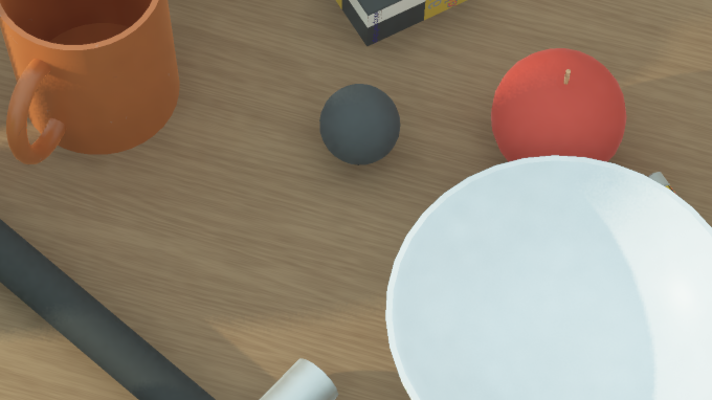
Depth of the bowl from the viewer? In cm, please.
91.6 cm

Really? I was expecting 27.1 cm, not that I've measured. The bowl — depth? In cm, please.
91.6 cm

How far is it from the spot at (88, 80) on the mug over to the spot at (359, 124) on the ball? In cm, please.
13.9 cm

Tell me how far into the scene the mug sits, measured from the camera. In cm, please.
87.8 cm

